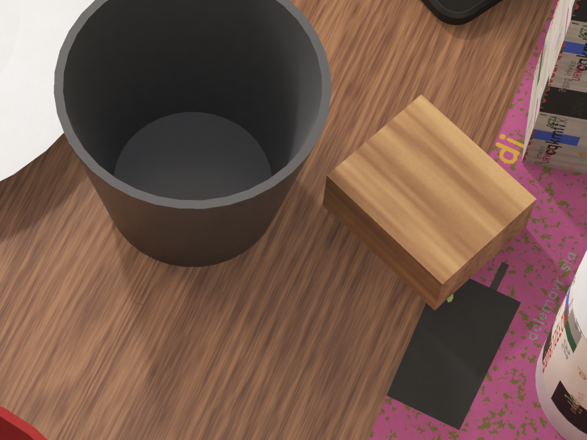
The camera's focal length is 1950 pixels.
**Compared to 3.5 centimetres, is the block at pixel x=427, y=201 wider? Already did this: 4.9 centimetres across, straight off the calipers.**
yes

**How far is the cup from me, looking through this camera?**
The depth is 57.9 centimetres.

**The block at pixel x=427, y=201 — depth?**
Depth: 55.3 centimetres.

